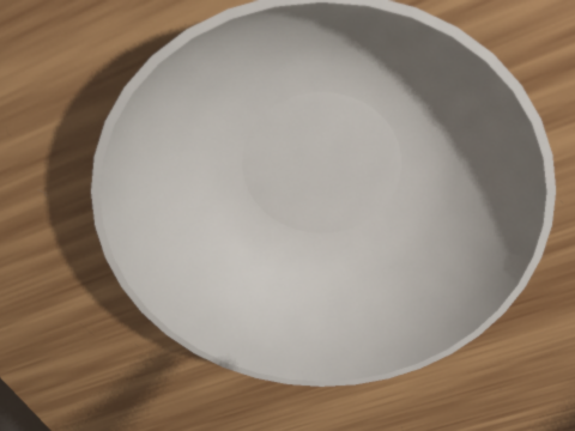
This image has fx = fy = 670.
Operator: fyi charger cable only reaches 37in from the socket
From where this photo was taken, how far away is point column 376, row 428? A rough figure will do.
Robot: Maybe 14in.
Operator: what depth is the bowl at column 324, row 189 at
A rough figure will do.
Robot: The depth is 11in.
